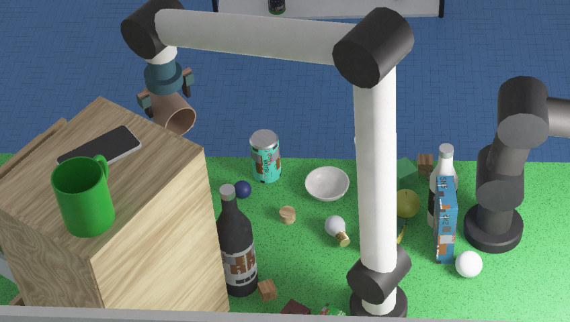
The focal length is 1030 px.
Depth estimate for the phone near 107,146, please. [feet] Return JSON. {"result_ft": 5.9}
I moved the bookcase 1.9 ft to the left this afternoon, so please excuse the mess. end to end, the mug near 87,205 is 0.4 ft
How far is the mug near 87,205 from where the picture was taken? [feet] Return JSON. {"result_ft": 5}
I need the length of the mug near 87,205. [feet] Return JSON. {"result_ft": 0.4}
